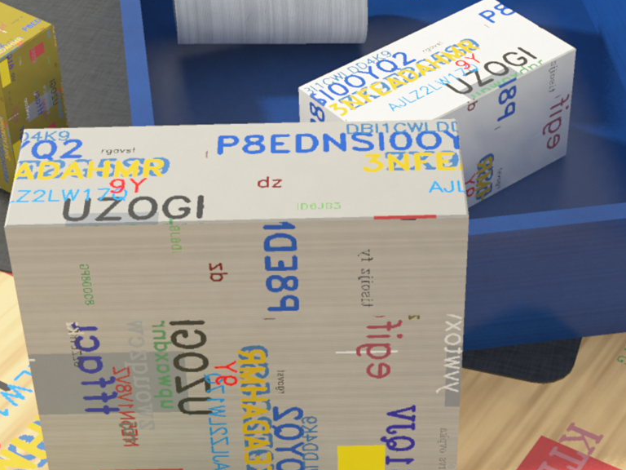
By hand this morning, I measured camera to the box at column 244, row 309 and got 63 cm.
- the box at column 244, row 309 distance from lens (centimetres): 63
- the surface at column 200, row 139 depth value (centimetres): 64
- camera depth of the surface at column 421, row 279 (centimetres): 62
